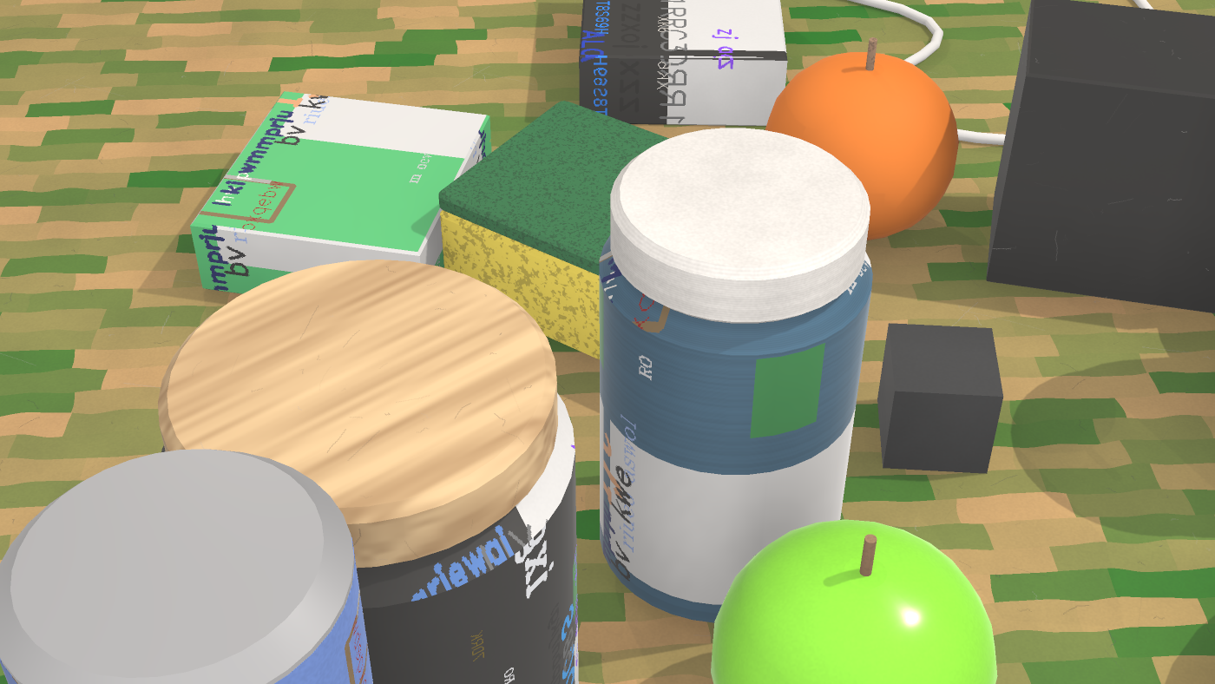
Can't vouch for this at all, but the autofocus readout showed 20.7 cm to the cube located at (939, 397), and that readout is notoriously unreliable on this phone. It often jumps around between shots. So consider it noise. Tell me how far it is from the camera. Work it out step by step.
Physical span: about 3.4 cm
Opposite edges: (878, 395), (1001, 401)
Span in pixels = sqrt((1001 - 878)^2 + (401 - 395)^2) = 123 px
Focal length: about 1610 px
Distance = focal length * physical span / span in pixels = 1610 * 3.4 / 123 = 44.5 cm
